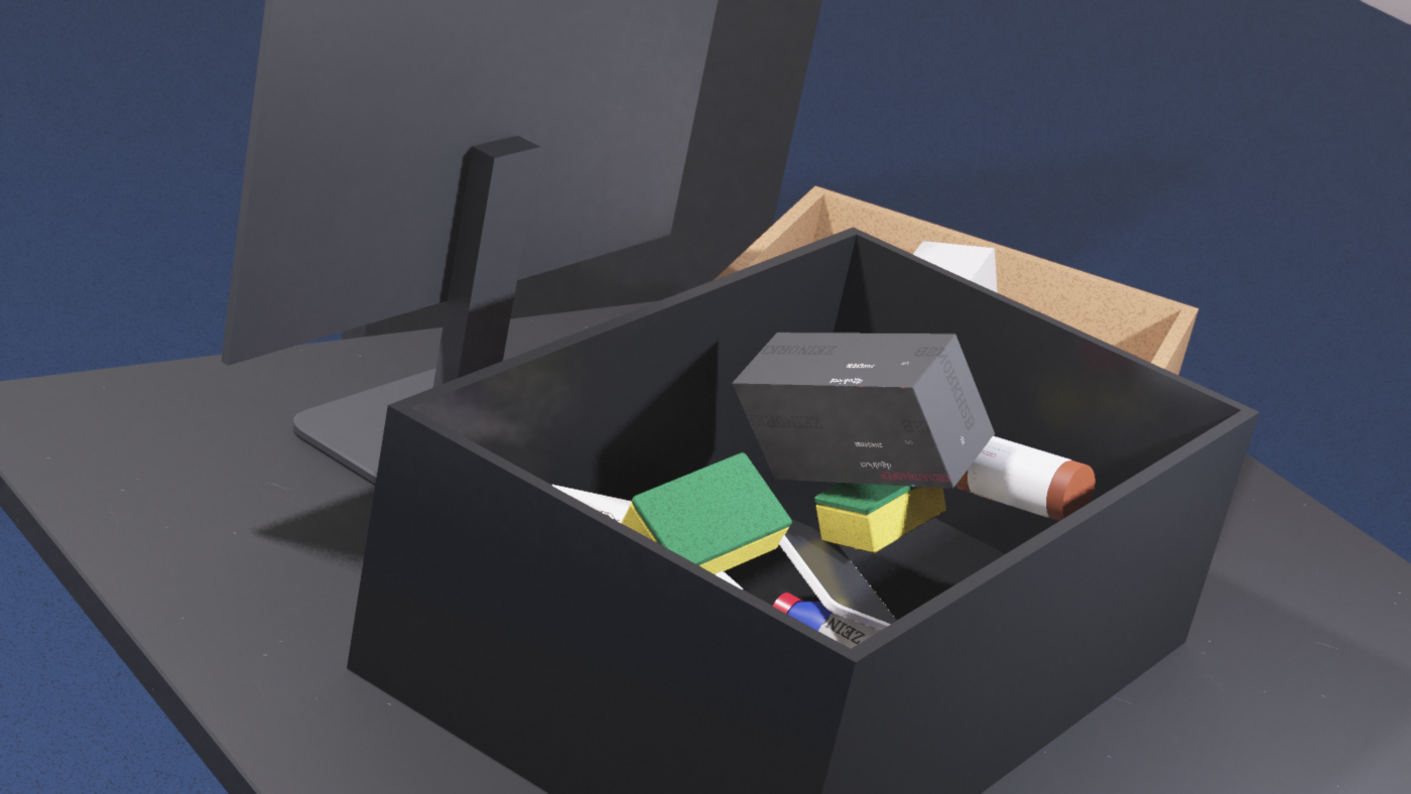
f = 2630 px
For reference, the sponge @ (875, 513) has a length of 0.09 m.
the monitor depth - 2.2 m
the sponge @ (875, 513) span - 0.09 m
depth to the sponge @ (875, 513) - 2.14 m
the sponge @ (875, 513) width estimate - 0.05 m
